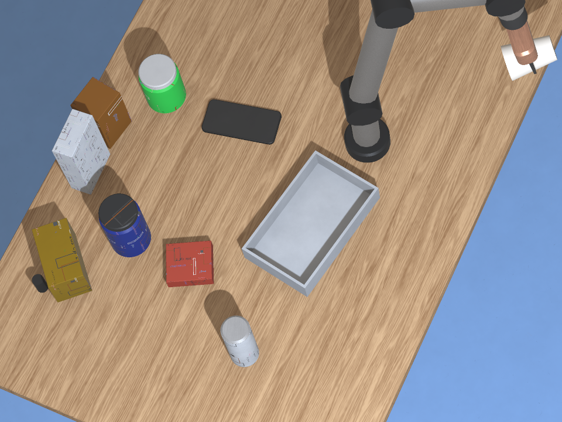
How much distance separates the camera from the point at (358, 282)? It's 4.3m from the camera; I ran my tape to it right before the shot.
4.3m
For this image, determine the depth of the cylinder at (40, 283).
about 4.34m
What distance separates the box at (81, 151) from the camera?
about 4.32m
